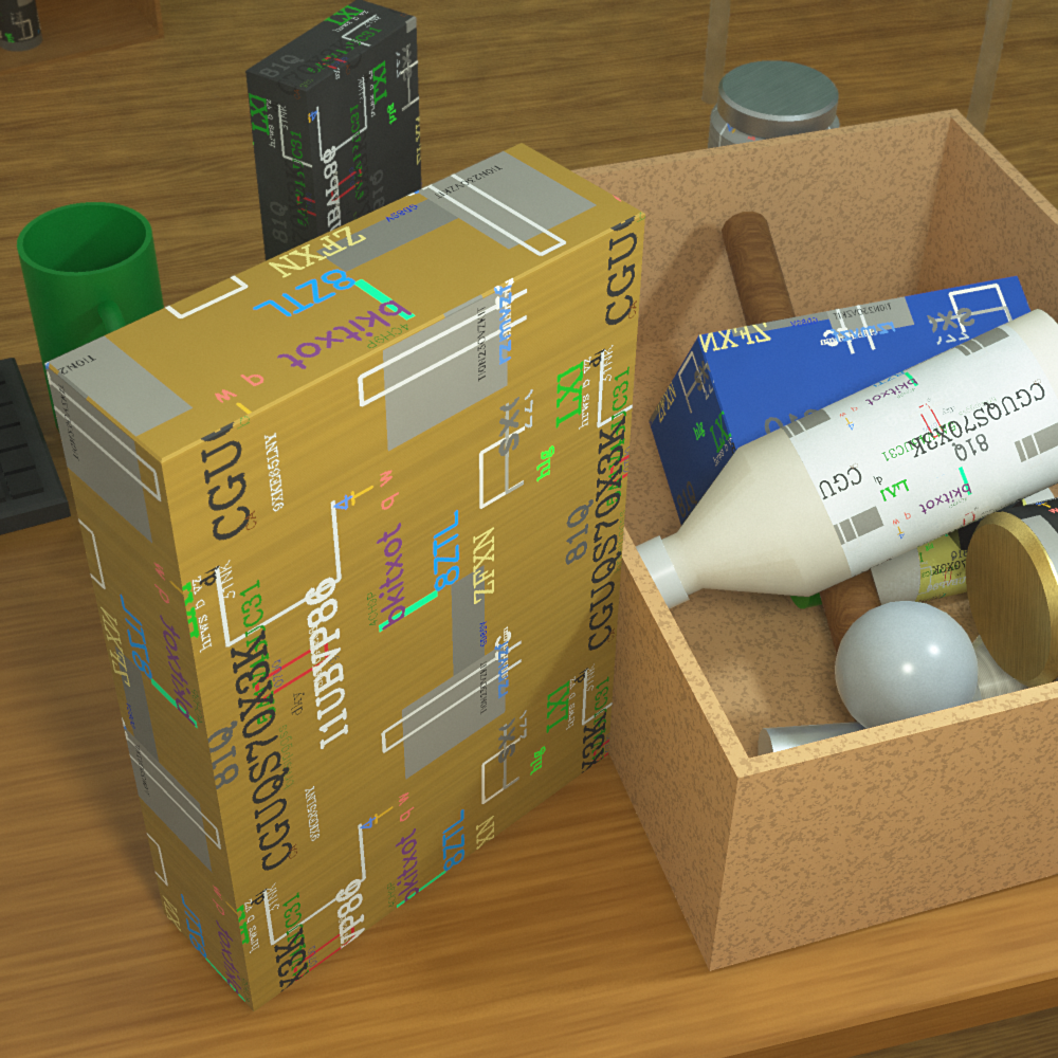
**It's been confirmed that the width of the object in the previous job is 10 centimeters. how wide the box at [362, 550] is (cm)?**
20

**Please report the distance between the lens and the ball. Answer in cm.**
68

